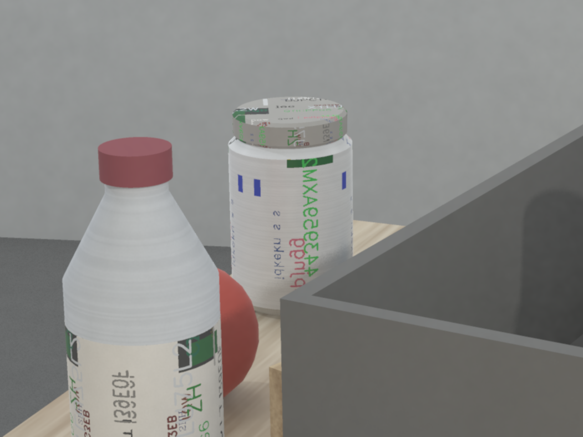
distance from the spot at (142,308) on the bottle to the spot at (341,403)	0.092 metres
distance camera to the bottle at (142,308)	0.726 metres
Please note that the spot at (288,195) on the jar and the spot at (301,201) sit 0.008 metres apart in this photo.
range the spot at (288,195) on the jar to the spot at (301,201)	0.008 metres
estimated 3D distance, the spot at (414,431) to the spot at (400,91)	2.458 metres
